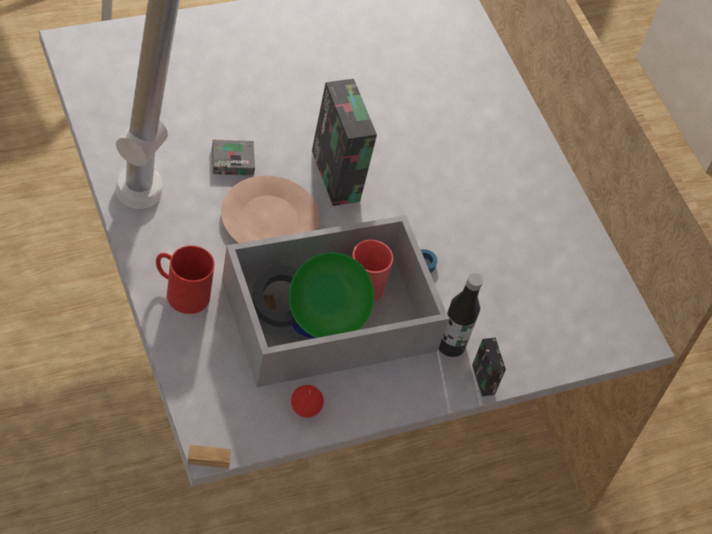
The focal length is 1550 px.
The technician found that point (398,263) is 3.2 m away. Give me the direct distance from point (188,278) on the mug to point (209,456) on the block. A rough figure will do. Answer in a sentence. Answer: Point (188,278) on the mug and point (209,456) on the block are 0.4 m apart.
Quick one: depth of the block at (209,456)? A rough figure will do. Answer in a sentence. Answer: Along the camera's viewing axis, the block at (209,456) is 2.9 m out.
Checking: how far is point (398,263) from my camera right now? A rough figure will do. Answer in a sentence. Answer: The z-distance from the camera to point (398,263) is 3.2 m.
